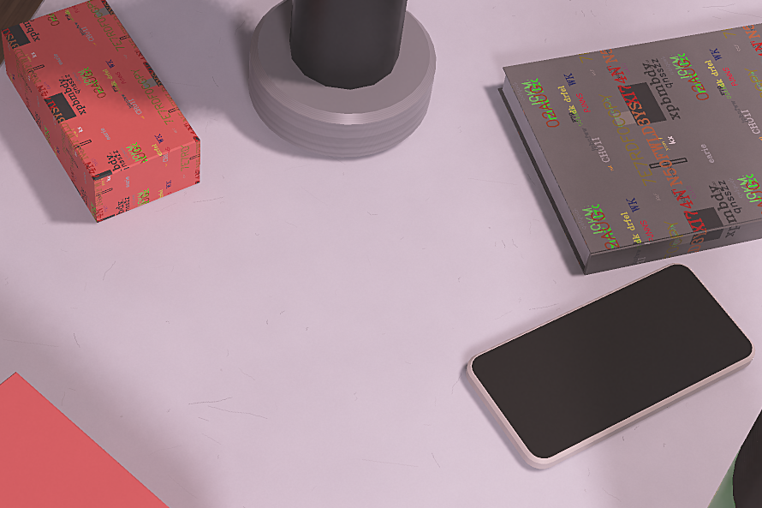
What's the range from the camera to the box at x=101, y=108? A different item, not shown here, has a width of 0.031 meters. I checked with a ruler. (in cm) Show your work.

True size ≈ 6.6 cm
Endpoints: (46, 138), (154, 73)
Size in the image = sqrt((154 - 46)^2 + (138 - 73)^2) = 126 px
Focal length ≈ 1610 px
Distance = focal length * true size / size in the image = 1610 * 6.6 / 126 = 84.3 cm
